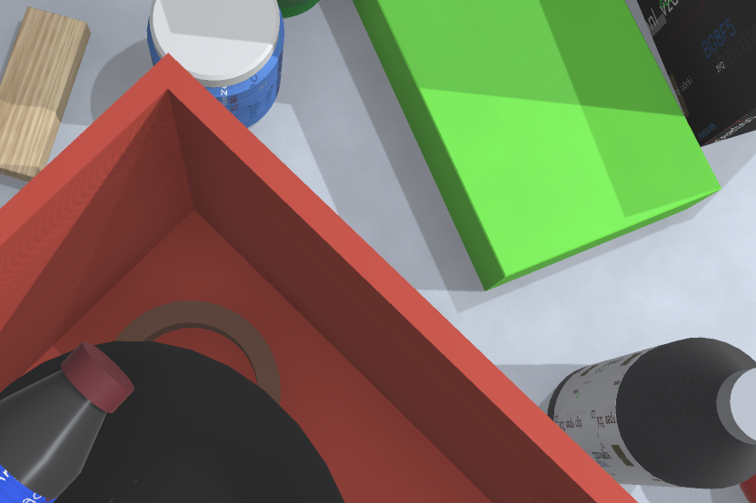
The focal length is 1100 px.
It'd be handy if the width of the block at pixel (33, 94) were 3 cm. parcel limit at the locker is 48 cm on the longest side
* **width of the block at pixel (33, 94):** 4 cm.
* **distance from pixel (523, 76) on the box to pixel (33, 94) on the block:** 28 cm.
